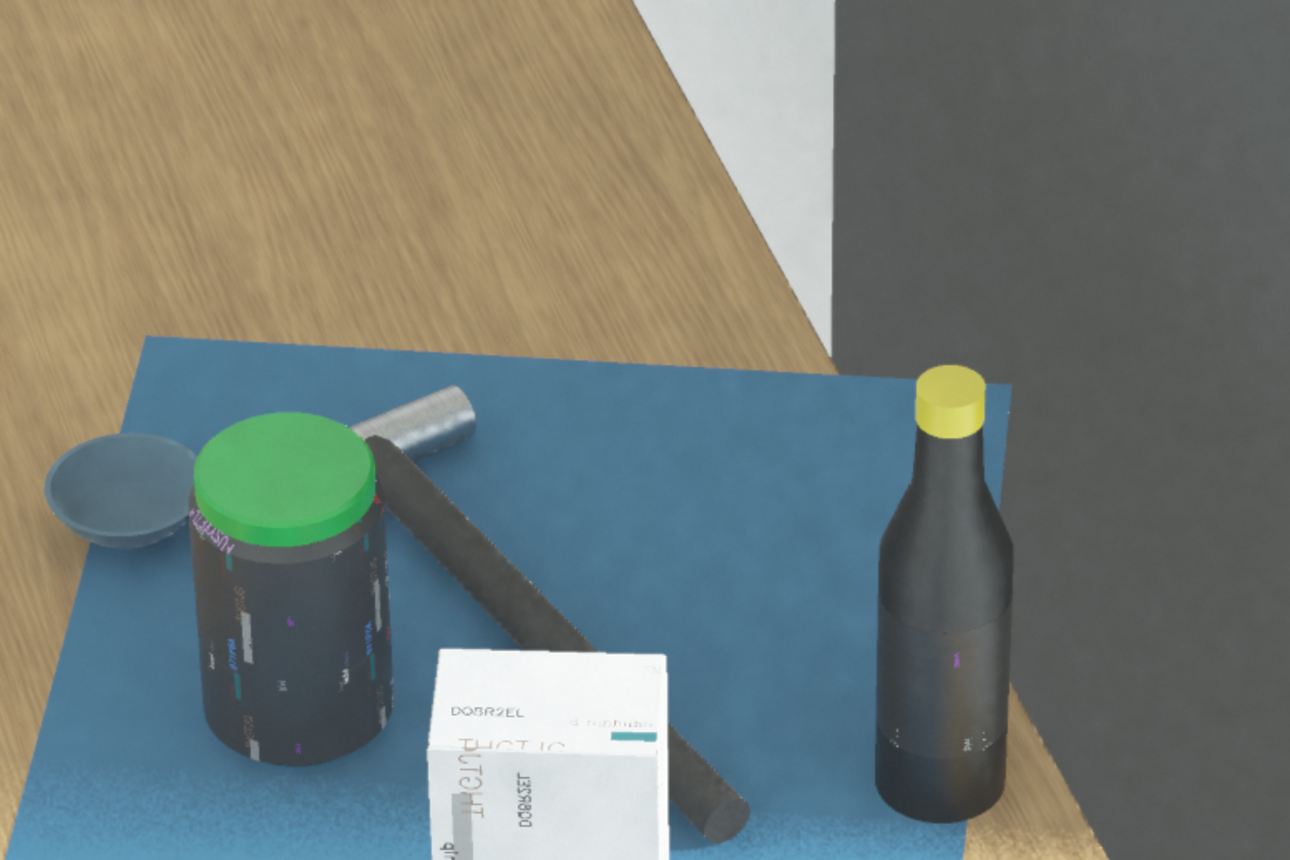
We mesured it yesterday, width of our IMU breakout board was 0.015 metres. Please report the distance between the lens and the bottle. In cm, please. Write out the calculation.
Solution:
True size ≈ 5.9 cm
Edges: (879, 592), (1012, 595)
Size in the image = √((1012 - 879)² + (595 - 592)²) = 133 px
Focal length ≈ 6320 px
Distance = focal length × true size / size in the image = 6320 × 5.9 / 133 = 280.4 cm
